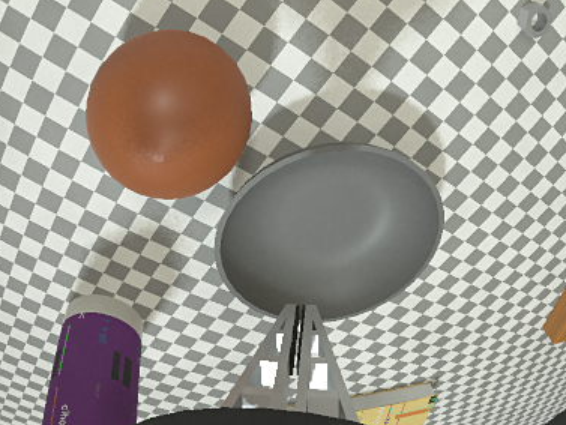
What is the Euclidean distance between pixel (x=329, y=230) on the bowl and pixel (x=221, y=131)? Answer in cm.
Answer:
12.2 cm
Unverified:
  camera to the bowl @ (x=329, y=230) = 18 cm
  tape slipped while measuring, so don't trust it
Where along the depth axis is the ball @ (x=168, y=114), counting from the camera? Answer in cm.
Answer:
14.5 cm
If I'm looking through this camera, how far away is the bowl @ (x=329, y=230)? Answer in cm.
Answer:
26.2 cm
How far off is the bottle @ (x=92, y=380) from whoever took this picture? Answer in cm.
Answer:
23 cm
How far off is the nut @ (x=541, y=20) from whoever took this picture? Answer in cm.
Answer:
19.7 cm
